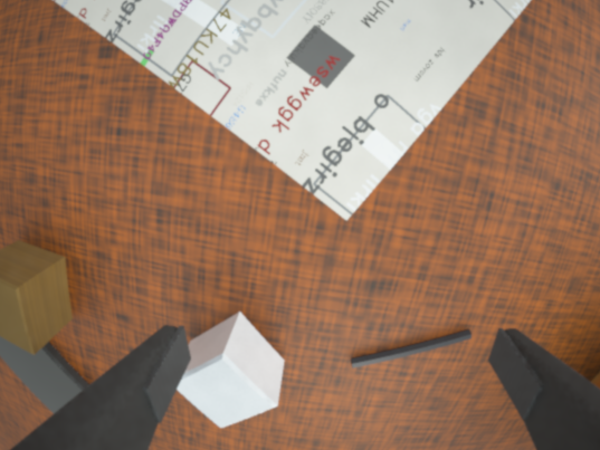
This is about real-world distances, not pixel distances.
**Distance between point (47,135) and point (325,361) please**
18 centimeters.

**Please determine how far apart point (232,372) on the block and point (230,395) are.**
1.4 centimeters.

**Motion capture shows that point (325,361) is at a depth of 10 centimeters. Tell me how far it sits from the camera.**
10 centimeters.

